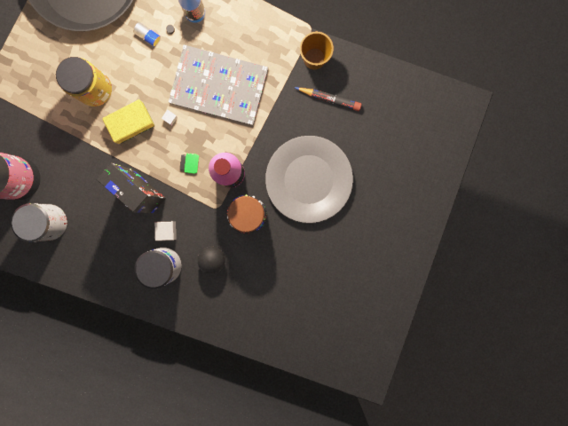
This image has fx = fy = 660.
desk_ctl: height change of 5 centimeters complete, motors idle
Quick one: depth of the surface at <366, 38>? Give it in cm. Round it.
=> approx. 206 centimeters
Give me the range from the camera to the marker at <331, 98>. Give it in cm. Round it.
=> approx. 135 centimeters
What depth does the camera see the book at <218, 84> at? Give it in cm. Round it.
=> approx. 136 centimeters
